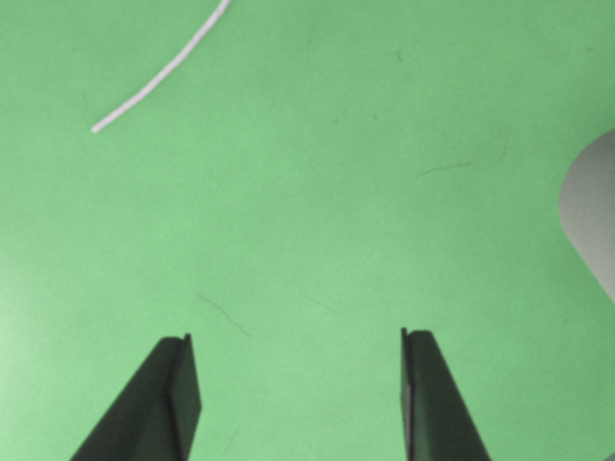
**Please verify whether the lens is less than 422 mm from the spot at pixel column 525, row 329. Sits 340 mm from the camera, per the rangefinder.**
Yes.

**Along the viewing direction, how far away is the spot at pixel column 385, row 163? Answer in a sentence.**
The z-distance from the camera to the spot at pixel column 385, row 163 is 306 mm.

